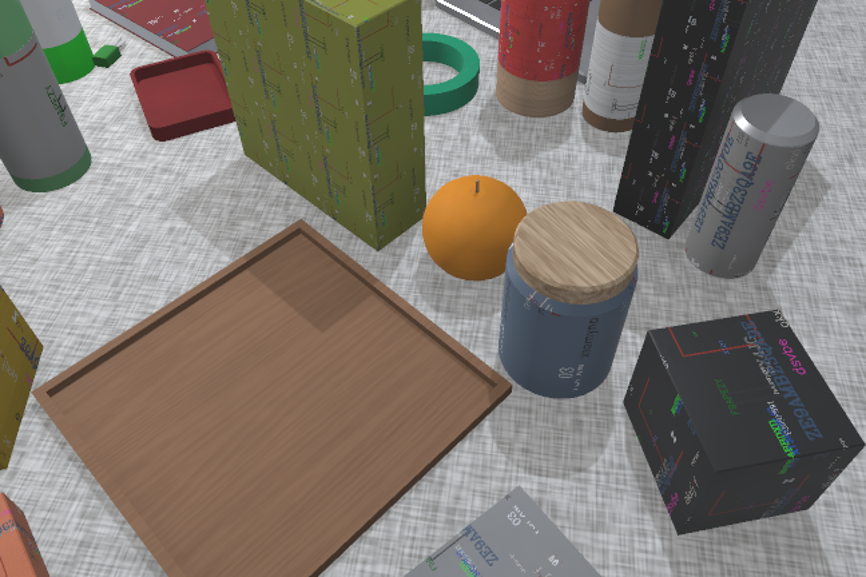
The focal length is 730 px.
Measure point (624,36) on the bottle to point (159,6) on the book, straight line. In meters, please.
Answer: 0.5
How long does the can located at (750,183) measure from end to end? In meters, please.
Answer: 0.137
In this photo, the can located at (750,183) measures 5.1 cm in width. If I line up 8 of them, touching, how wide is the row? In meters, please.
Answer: 0.408
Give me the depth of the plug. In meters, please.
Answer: 0.732
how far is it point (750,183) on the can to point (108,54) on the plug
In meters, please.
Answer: 0.611
